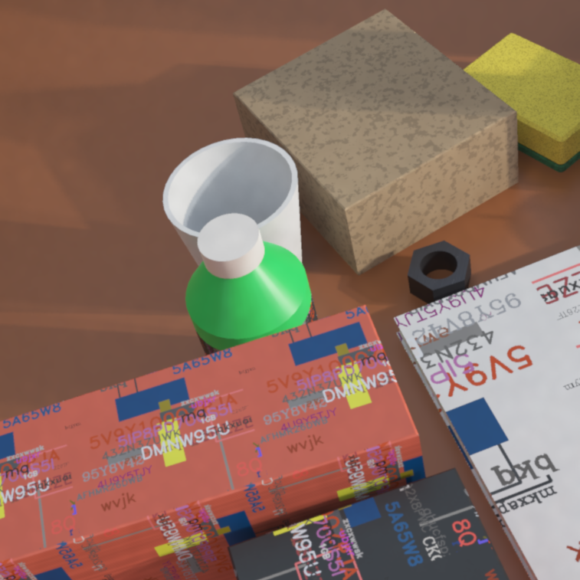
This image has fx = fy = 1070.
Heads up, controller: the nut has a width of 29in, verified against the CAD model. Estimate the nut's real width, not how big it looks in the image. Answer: It looks closer to 1.4in, so I'd double-check that 29in.
